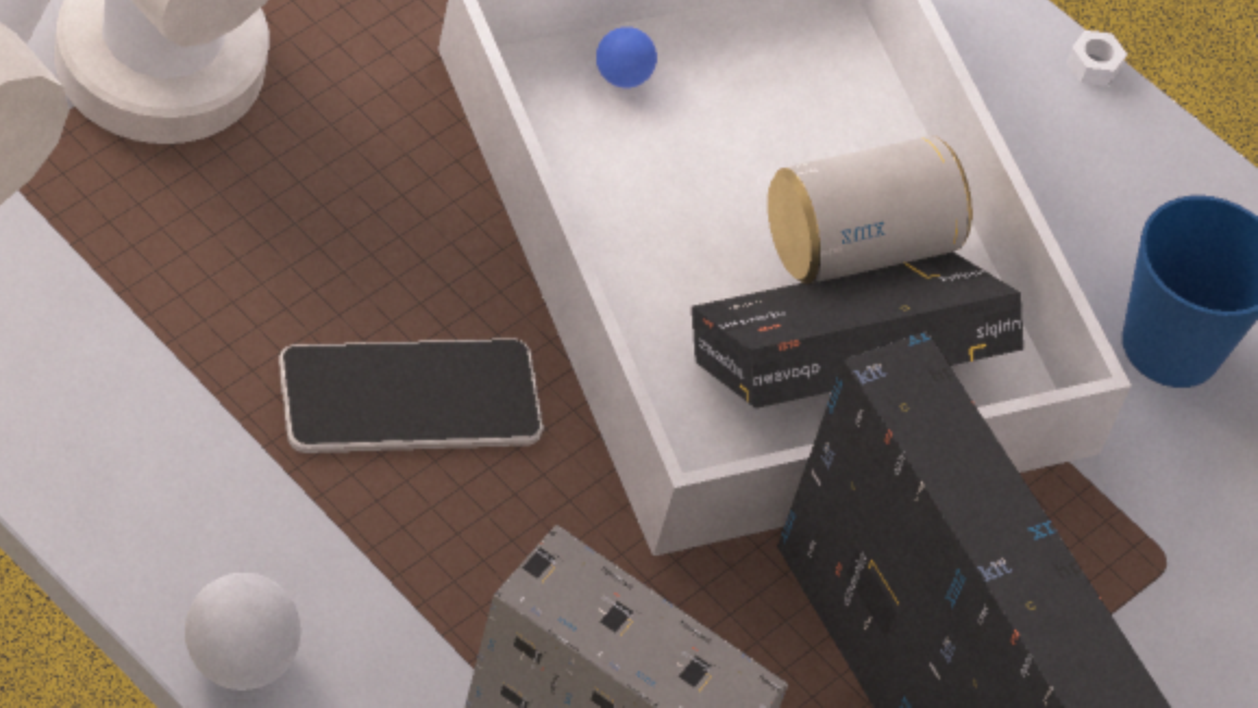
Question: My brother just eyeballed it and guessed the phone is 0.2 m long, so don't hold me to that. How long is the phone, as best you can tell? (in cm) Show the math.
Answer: Distance from the camera: about 247.2 cm
Opposite edges: (284, 399), (537, 391)
Size in pixels = sqrt((537 - 284)^2 + (399 - 391)^2) = 253 px
Focal length: about 4060 px
Actual size = distance from the camera * size in pixels / focal length = 247.2 * 253 / 4060 = 15.4 cm
